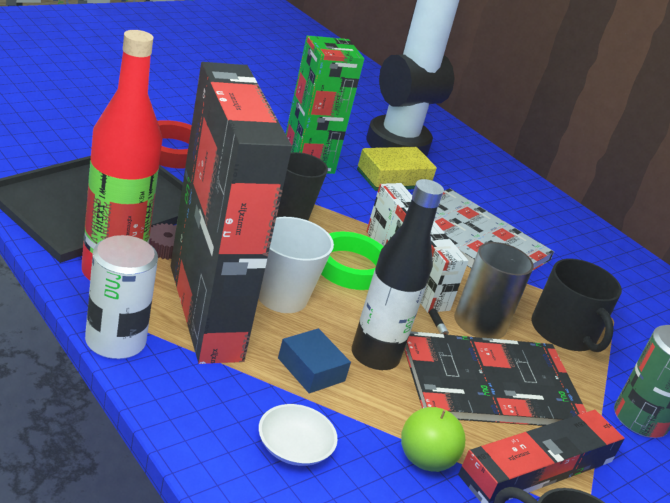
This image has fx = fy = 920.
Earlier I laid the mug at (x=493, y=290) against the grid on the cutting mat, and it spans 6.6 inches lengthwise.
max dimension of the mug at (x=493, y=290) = 6.6 inches
